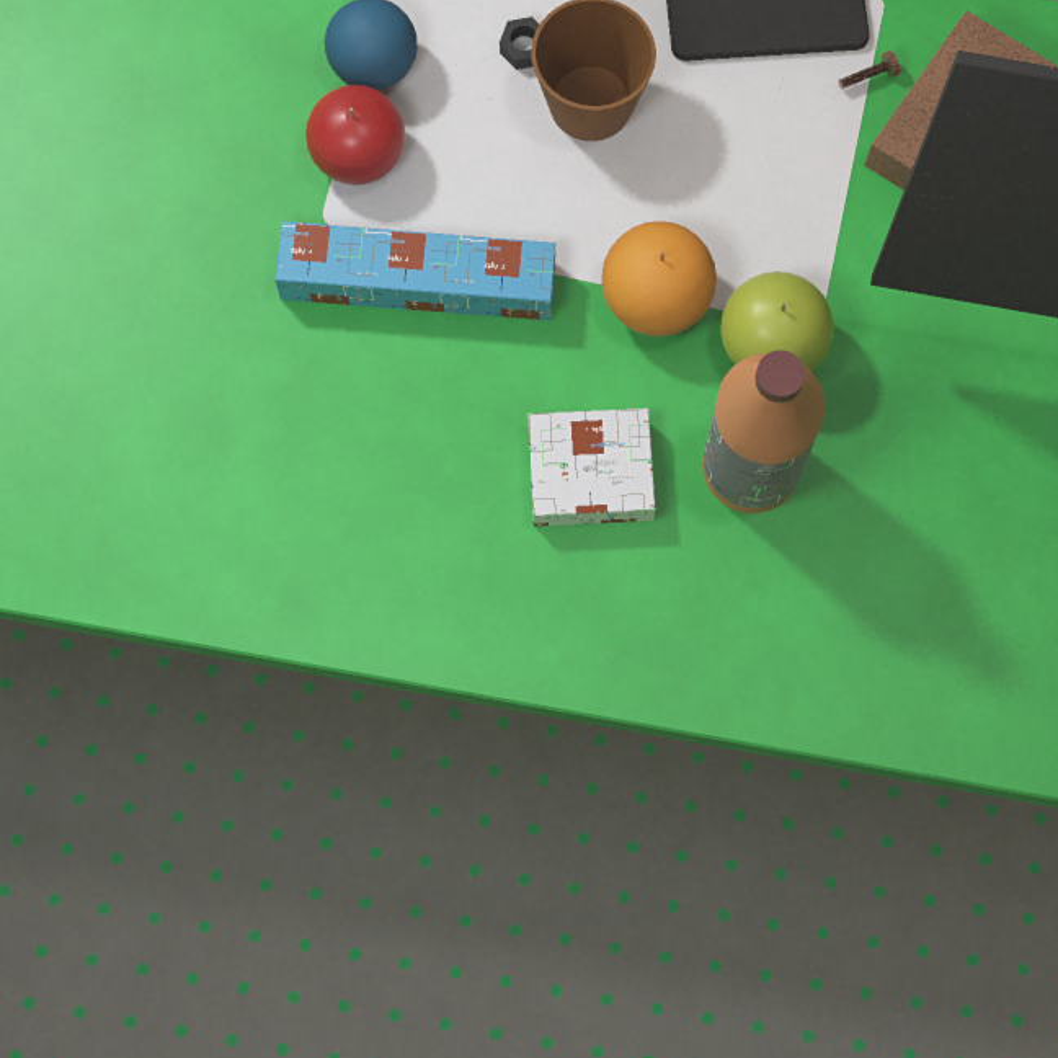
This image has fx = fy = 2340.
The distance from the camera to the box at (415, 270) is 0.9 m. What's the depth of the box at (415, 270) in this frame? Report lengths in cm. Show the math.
Depth ≈ 90.0 cm (as stated)
Answer: 90.0 cm
